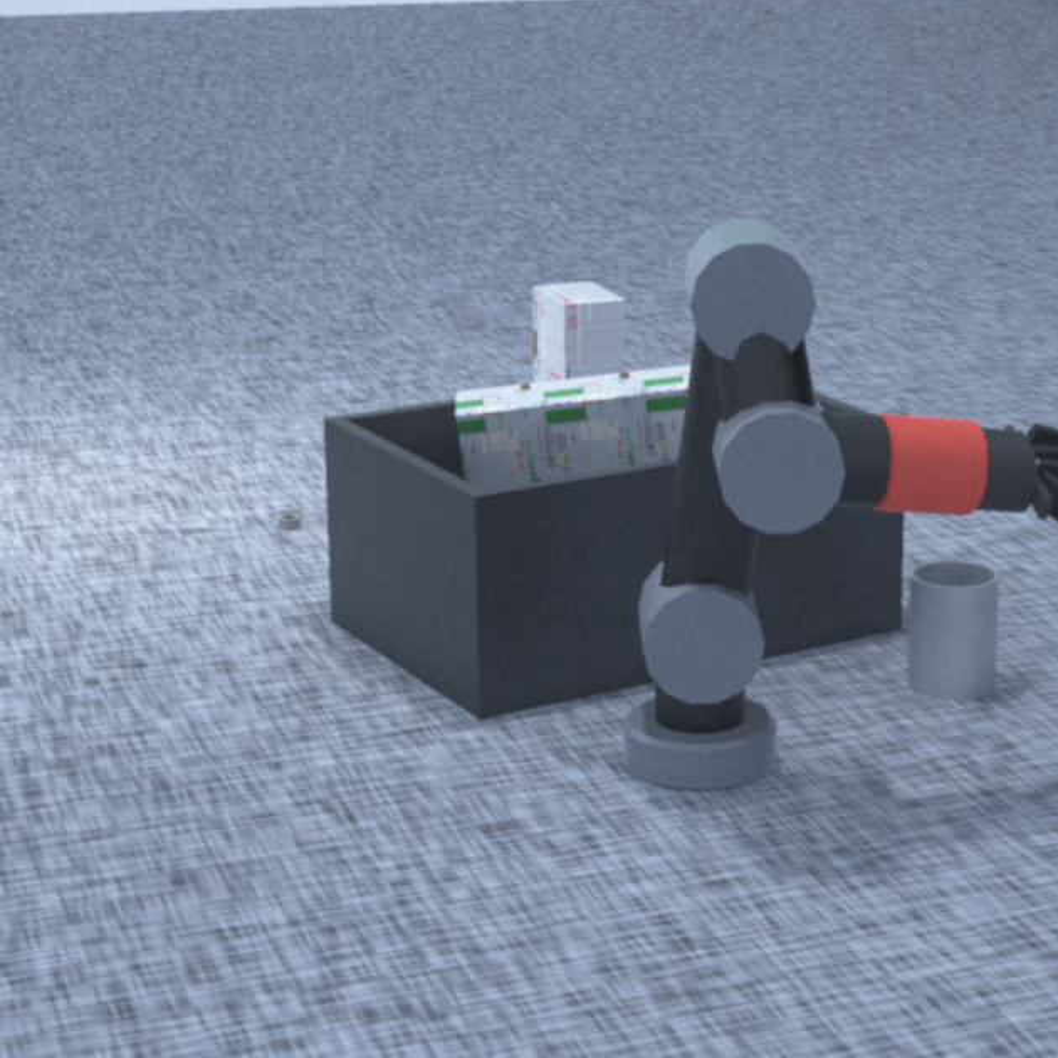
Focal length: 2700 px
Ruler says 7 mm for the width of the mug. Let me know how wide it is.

7 mm can't be right. It looks like about 7 cm.

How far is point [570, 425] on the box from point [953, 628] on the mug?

approximately 34 cm

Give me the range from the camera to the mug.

approximately 201 cm

